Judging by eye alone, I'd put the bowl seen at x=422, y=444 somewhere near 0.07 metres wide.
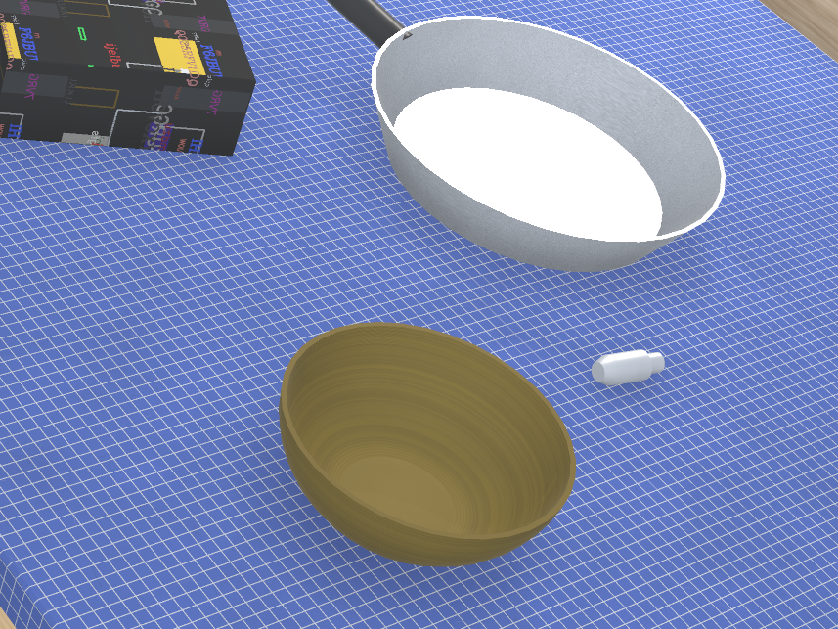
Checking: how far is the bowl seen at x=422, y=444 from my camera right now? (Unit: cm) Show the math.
Actual size ≈ 15.6 cm
Edges: (284, 379), (555, 514)
Size in pixels = √((555 - 284)² + (514 - 379)²) = 303 px
Focal length ≈ 2210 px
Depth = focal length × actual size / size in pixels = 2210 × 15.6 / 303 = 113.8 cm
